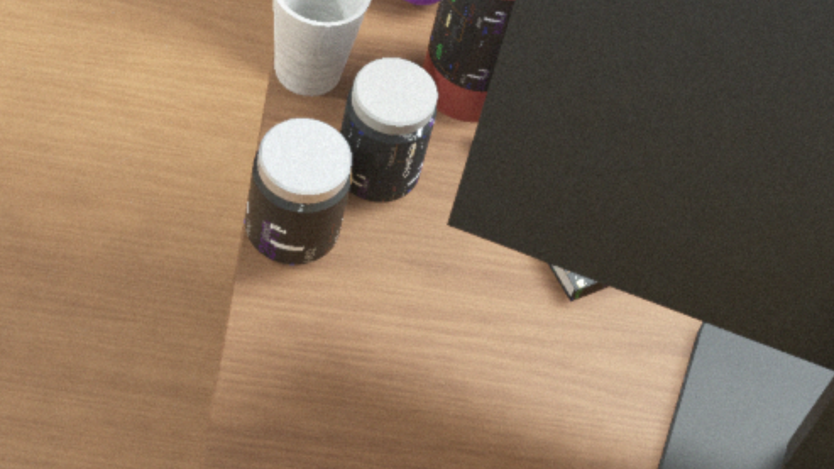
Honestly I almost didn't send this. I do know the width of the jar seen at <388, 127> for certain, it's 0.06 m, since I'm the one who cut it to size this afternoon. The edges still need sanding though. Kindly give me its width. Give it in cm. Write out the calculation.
Physical size ≈ 6.0 cm, as given
No estimate is needed, so the answer is 6.0 cm.
